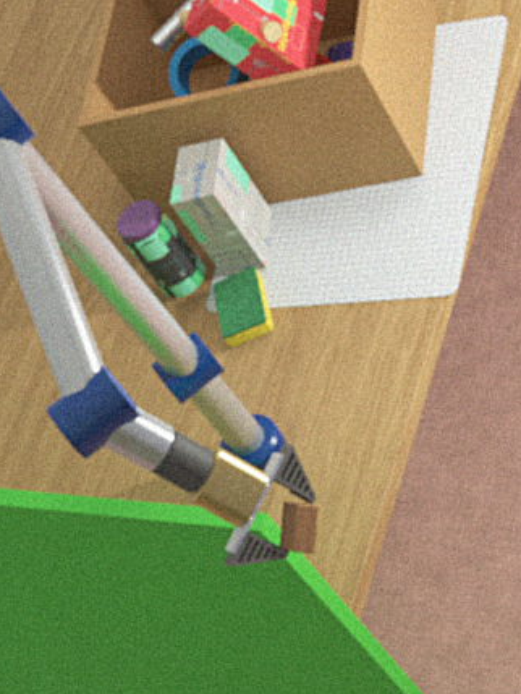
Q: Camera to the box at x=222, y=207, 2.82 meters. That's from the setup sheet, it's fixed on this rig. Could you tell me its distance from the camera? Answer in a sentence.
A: The camera sees the box at x=222, y=207 at a depth of 2.82 meters.
